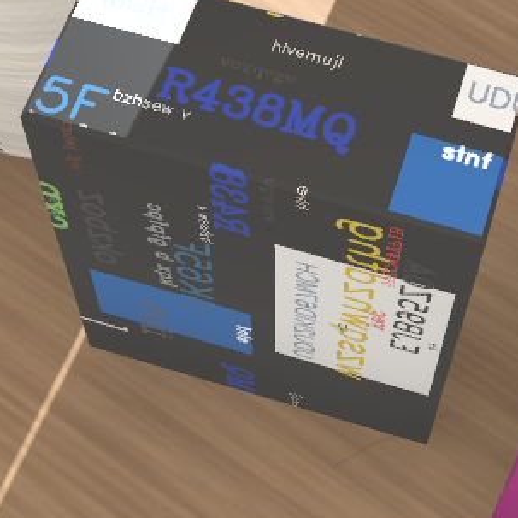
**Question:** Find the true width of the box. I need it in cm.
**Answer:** 6.8 centimeters.

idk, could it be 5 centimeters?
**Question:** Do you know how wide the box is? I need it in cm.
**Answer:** 6.8 centimeters.

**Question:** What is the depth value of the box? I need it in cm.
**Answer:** 19.4 centimeters.

